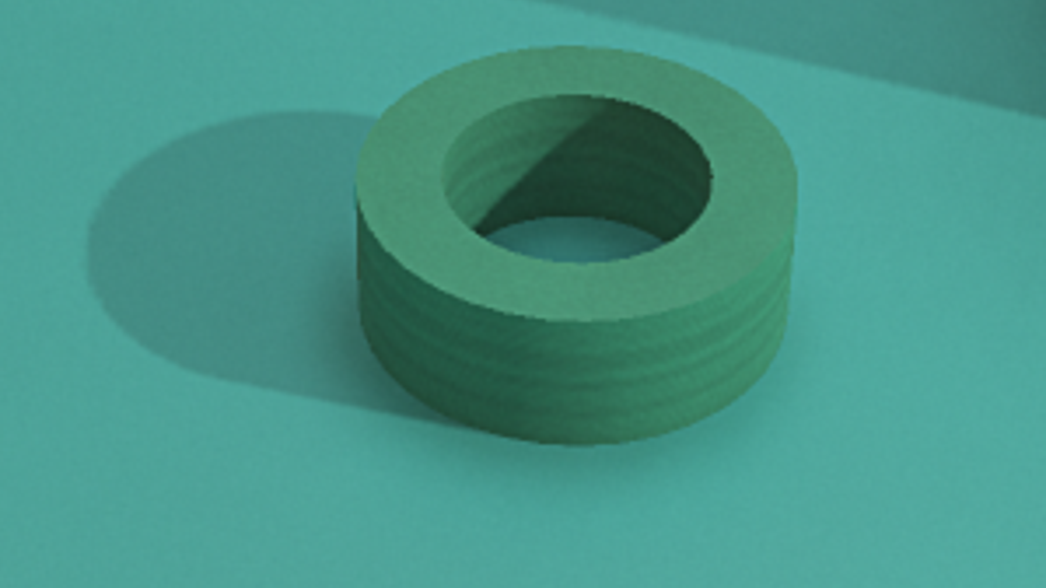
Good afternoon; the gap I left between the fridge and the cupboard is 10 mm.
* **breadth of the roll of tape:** 50 mm.
